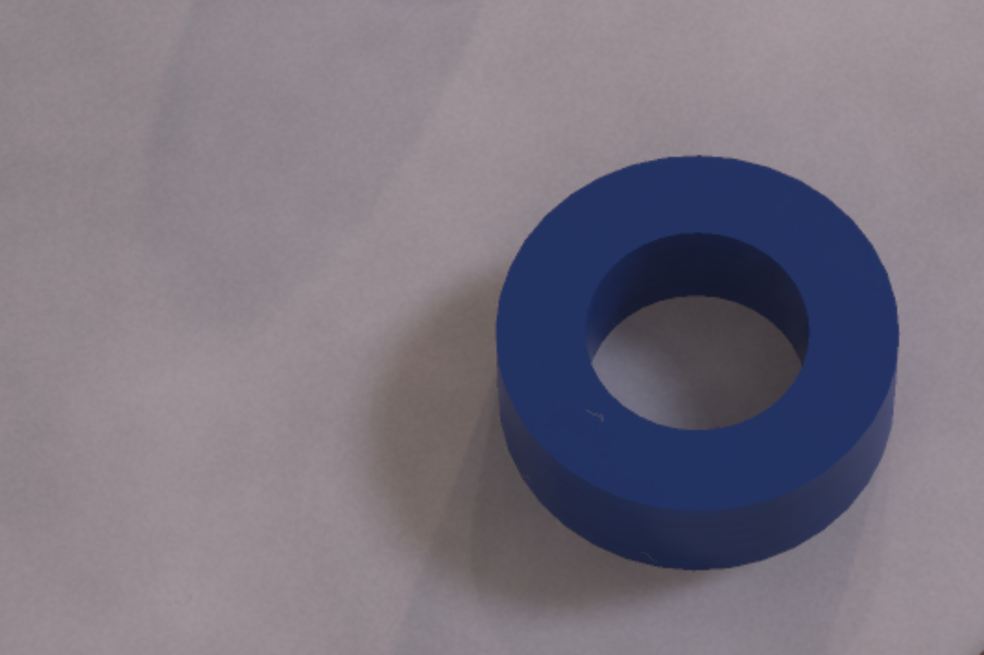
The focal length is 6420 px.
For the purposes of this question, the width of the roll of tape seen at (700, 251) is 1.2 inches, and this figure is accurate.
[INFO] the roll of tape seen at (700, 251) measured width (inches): 1.2
